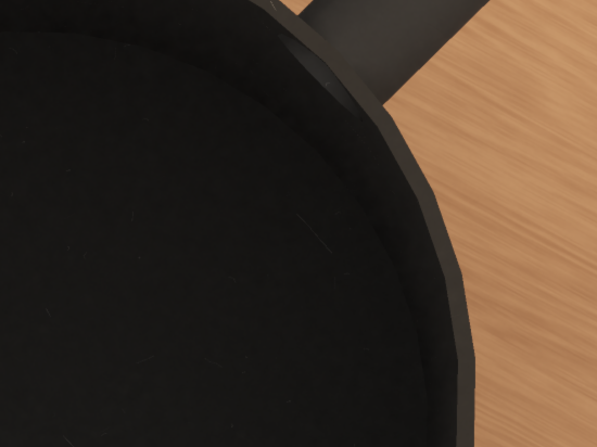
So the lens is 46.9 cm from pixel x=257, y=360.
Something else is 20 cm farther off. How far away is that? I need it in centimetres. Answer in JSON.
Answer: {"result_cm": 66.9}
